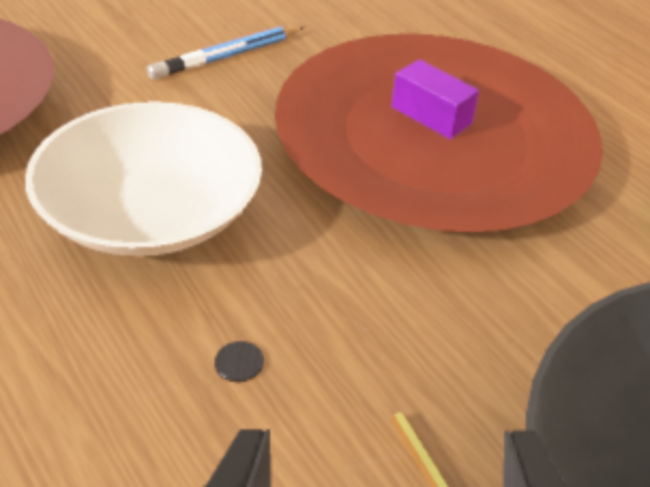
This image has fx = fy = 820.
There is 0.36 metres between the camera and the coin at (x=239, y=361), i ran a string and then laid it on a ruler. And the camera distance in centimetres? 36 cm.
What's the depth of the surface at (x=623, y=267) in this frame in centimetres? 41.5 cm.
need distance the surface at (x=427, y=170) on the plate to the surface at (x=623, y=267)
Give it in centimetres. 11.8 cm.
